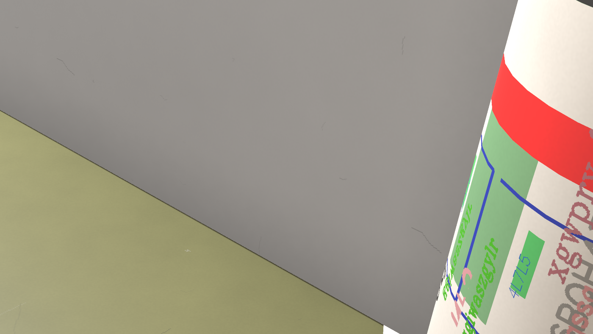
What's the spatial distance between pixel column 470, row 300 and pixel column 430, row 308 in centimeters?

About 9.5 cm.

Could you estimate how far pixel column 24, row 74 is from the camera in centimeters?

About 38.3 cm.

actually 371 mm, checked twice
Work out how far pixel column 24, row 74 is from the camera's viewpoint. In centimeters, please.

37.1 cm.

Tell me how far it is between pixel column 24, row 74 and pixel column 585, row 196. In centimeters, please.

About 30.3 cm.

